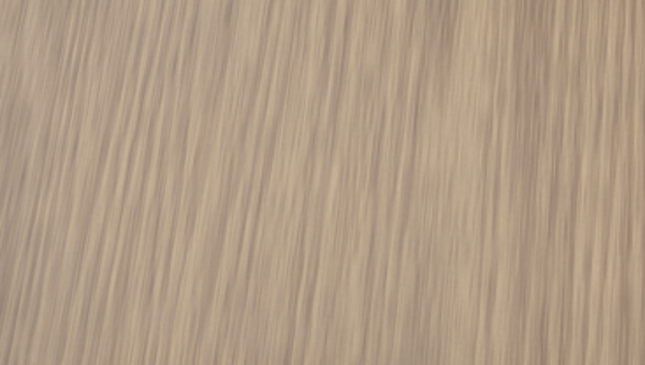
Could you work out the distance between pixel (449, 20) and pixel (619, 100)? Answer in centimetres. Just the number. 4.5
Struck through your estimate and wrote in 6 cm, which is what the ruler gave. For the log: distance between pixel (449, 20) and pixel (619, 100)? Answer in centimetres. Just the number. 6
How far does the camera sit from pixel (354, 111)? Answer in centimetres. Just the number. 30.6
